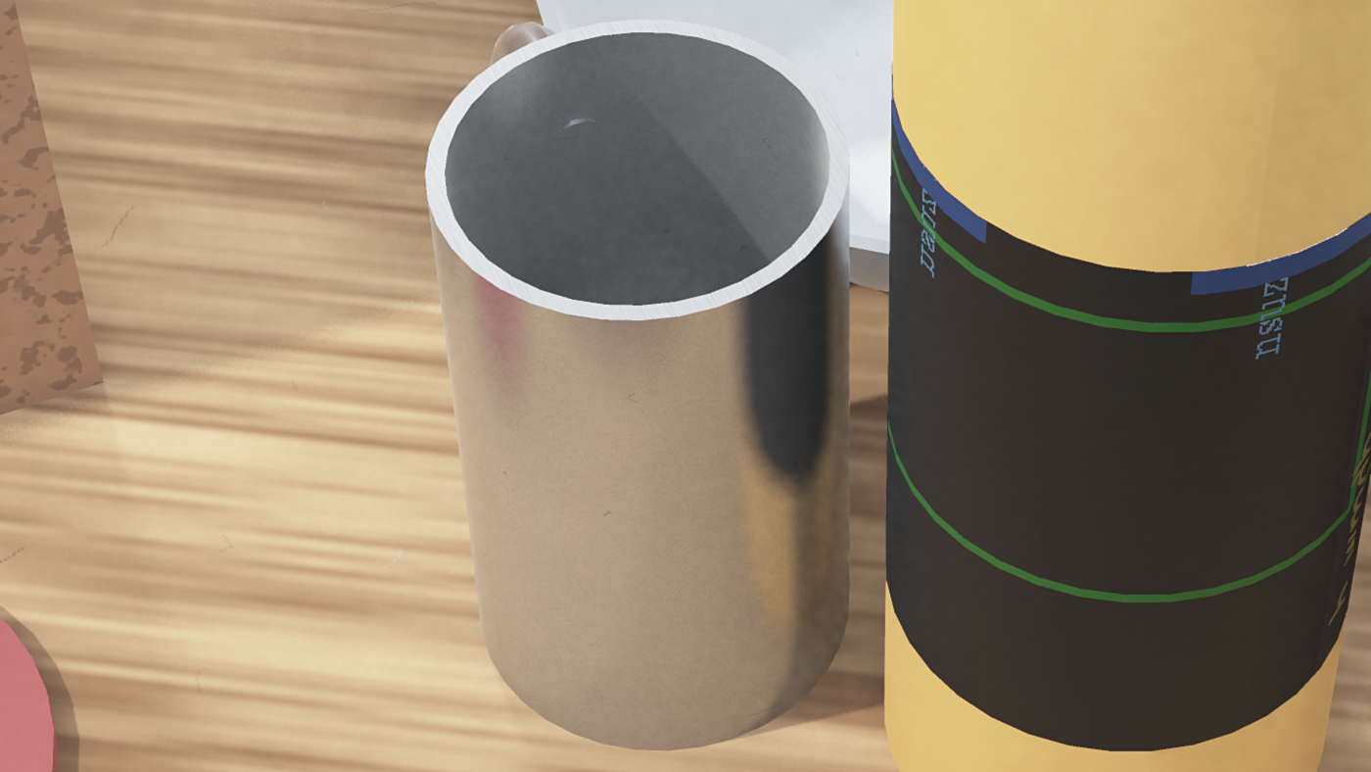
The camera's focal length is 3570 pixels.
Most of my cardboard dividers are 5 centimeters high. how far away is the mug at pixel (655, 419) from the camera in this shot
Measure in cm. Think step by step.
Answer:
Actual span: about 6.4 cm
Edge pixels: (450, 385), (848, 385)
Apparent span = 848 - 450 = 398 px
Distance from the camera = focal length * actual span / apparent span = 3570 * 6.4 / 398 = 57.4 cm
